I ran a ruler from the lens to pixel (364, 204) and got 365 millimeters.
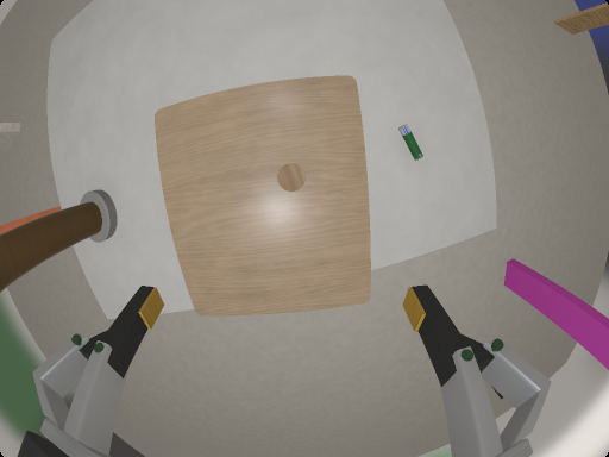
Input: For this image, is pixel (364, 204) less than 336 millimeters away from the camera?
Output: No.
